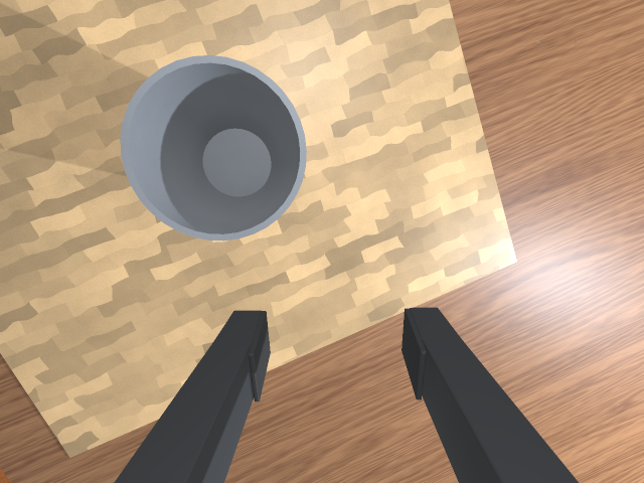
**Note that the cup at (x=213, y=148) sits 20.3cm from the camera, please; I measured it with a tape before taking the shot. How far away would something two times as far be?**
40.6cm

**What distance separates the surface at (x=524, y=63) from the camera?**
~22.8cm

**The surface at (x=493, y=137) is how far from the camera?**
~23.4cm

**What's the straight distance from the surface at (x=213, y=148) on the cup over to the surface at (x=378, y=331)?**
~16.3cm

